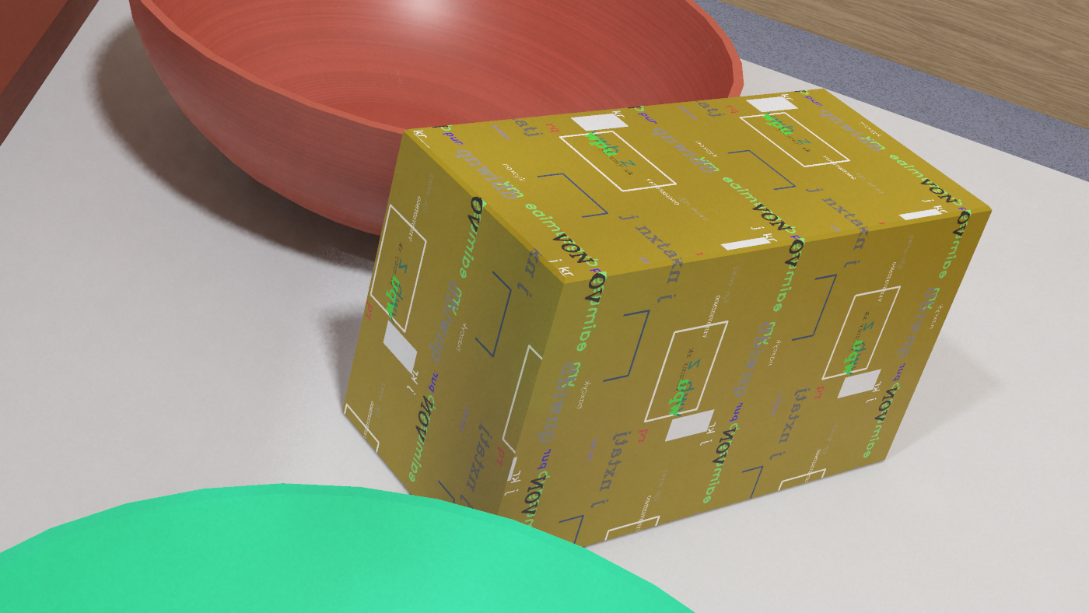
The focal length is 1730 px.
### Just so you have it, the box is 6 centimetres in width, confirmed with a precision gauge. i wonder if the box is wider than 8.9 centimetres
No.

